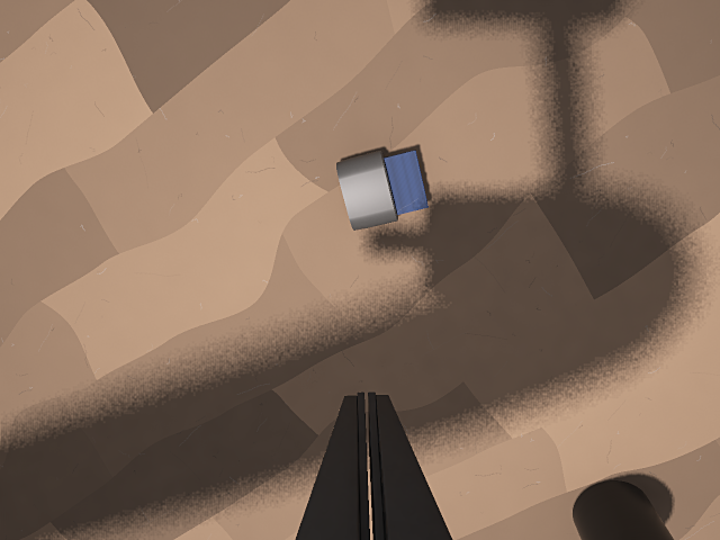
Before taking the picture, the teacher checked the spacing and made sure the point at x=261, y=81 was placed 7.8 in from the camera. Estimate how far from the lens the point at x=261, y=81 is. 7.8 in.
